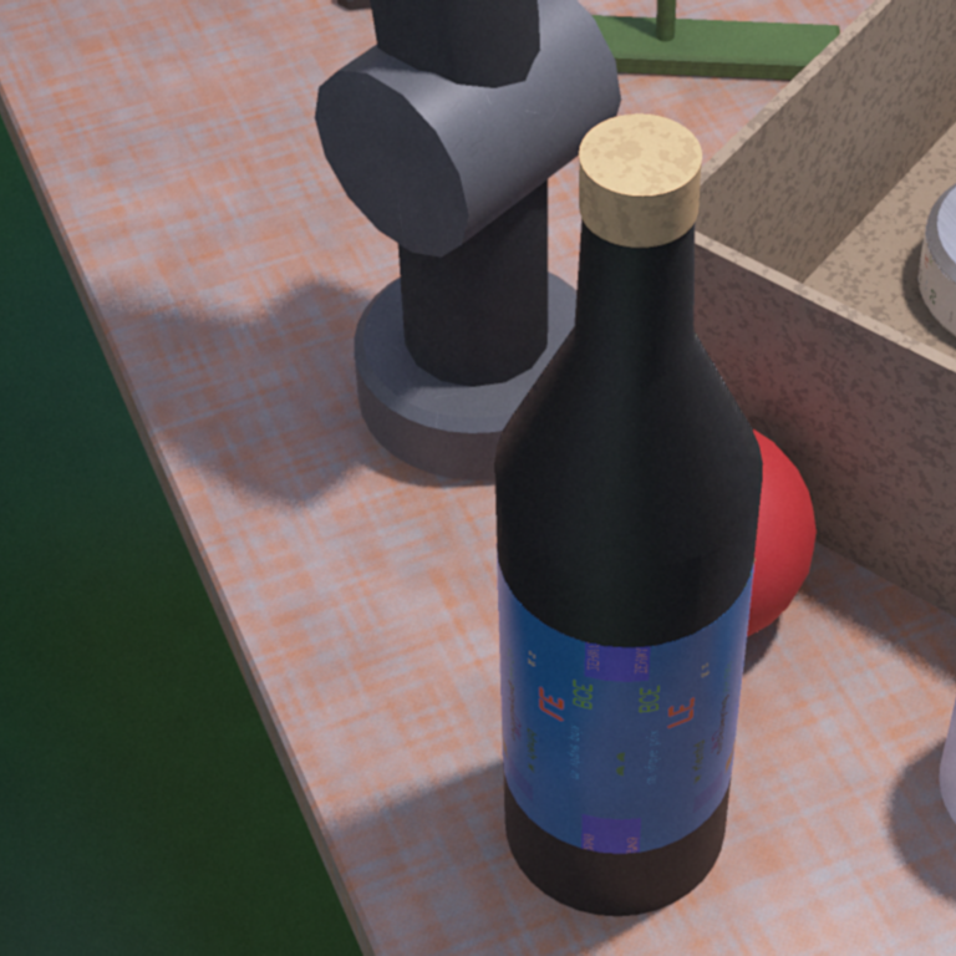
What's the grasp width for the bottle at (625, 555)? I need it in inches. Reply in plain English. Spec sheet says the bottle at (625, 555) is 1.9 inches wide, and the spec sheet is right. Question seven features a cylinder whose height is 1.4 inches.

1.9 inches wide.

